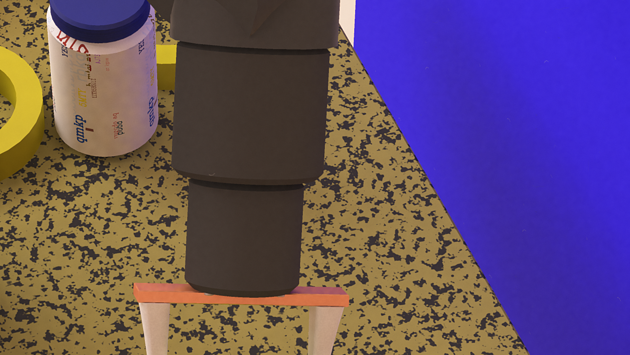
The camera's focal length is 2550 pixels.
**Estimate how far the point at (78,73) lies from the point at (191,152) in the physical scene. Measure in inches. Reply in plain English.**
The direct distance between the point at (191,152) and the point at (78,73) works out to 14.2 inches.

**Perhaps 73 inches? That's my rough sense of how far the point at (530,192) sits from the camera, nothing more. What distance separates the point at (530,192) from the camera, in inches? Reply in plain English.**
Measured from the camera, the point at (530,192) is 72.7 inches away.

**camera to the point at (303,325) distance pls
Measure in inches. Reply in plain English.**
The point at (303,325) is at a depth of 59.5 inches.

